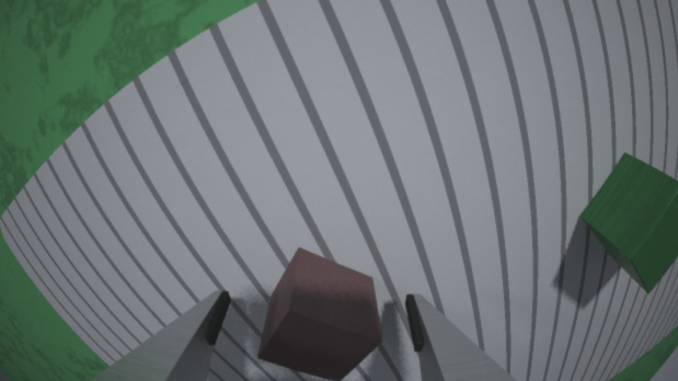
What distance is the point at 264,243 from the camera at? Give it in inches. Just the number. 4.7
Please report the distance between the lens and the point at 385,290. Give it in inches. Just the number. 5.2
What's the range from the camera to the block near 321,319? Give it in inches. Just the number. 3.6
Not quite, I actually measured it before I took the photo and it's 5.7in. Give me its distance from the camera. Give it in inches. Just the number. 5.7
